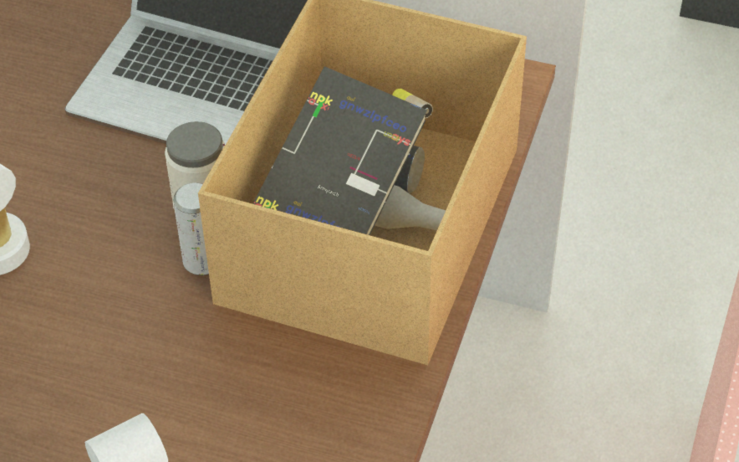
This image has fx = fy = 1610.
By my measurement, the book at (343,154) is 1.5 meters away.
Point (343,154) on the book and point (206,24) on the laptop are 0.33 meters apart.
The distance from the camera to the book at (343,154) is 1.5 meters.
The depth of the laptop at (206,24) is 1.76 meters.
